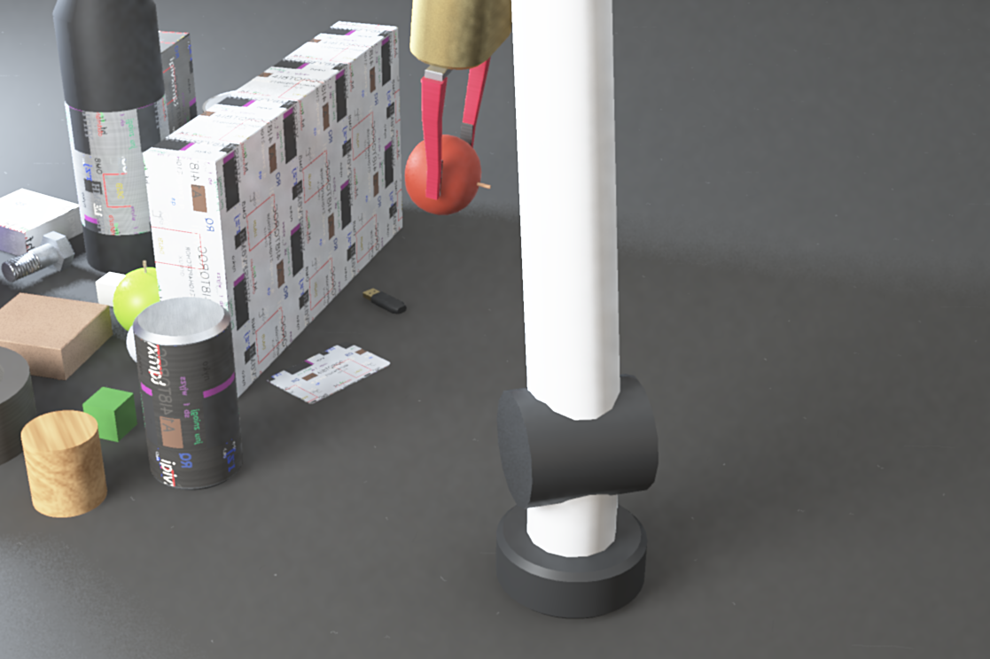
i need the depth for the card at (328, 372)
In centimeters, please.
114.9 centimeters
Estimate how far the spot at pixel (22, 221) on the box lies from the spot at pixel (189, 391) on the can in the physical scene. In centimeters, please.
46.7 centimeters
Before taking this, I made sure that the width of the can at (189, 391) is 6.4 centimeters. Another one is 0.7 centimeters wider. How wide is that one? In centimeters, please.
7.1 centimeters
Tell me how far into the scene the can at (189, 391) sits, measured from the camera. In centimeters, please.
97 centimeters
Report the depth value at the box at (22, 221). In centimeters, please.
136.4 centimeters
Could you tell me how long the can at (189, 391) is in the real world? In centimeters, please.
13.4 centimeters
